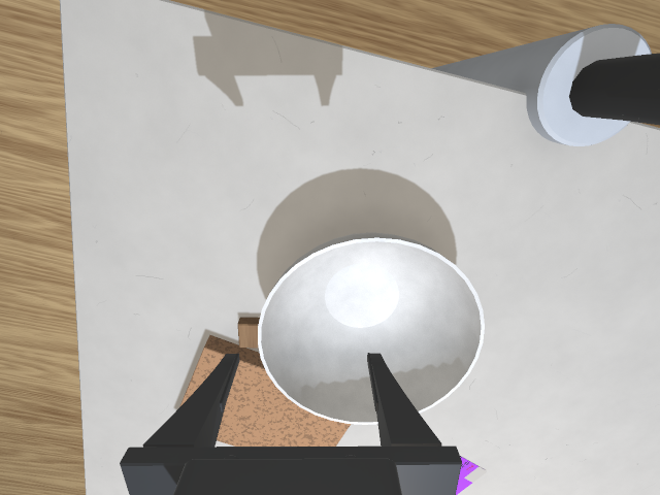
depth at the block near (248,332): 0.379 m
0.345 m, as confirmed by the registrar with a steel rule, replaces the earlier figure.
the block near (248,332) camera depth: 0.345 m
